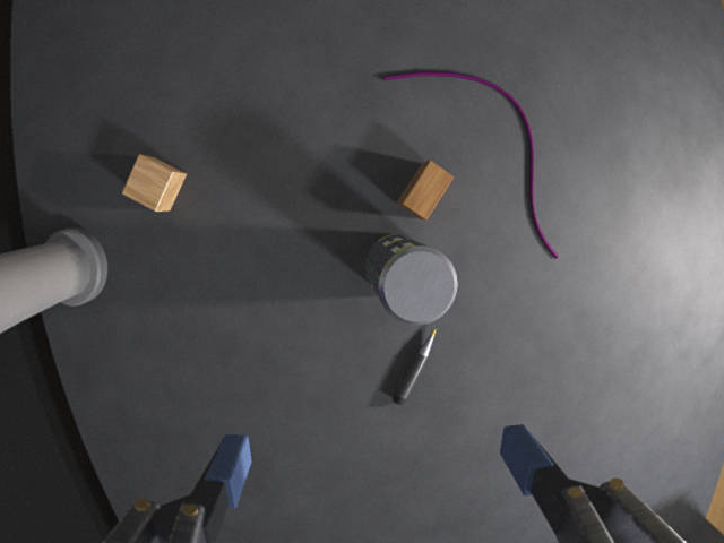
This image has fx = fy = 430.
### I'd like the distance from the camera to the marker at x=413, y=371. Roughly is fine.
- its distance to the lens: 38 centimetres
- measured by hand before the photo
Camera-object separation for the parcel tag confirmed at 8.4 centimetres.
38 centimetres.

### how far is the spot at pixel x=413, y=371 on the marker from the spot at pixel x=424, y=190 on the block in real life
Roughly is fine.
16 centimetres.

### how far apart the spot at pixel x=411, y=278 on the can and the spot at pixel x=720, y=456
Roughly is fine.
63 centimetres.

